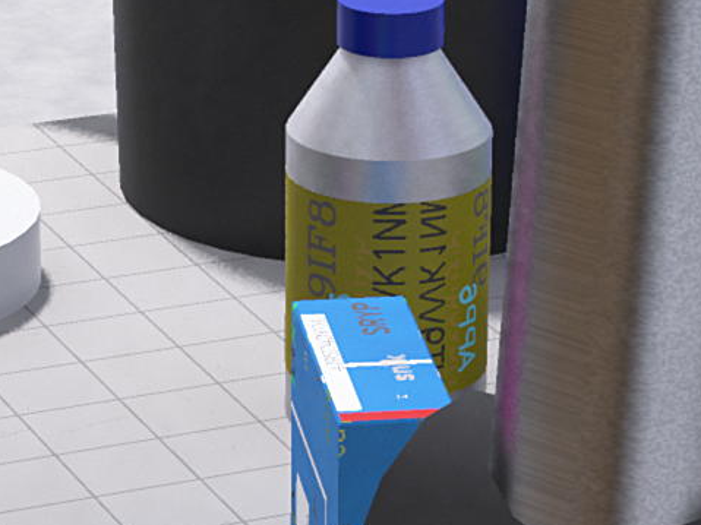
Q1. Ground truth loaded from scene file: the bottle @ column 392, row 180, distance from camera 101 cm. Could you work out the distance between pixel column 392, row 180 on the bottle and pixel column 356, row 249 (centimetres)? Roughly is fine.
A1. 2 cm

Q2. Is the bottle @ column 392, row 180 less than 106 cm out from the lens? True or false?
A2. True.

